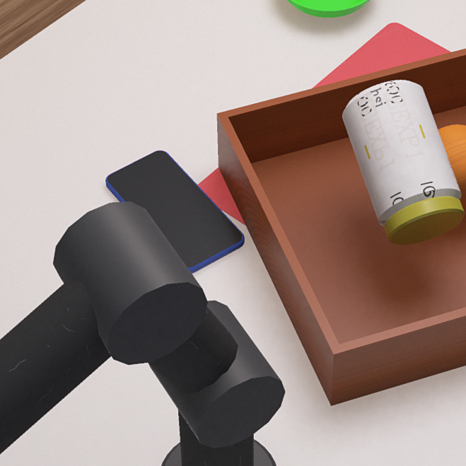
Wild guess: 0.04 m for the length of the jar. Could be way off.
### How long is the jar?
Around 0.14 m

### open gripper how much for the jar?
Around 0.08 m

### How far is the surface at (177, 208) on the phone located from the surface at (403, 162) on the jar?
Around 0.24 m

